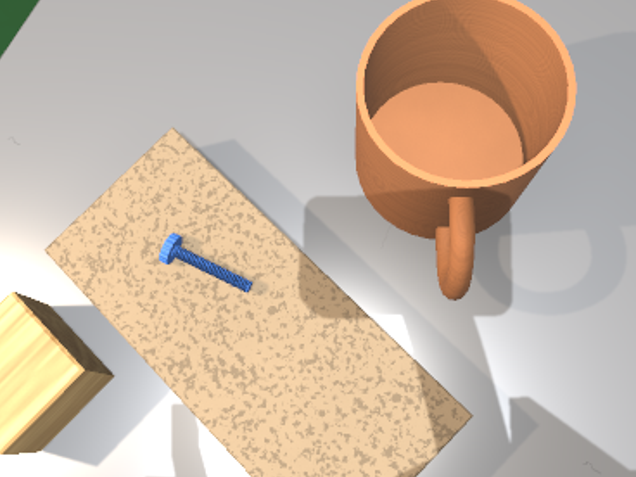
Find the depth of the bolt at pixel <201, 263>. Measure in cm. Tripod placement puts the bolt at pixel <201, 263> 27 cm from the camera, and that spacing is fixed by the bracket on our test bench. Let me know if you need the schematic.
27
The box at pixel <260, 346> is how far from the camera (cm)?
27
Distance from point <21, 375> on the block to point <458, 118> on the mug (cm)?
17.9
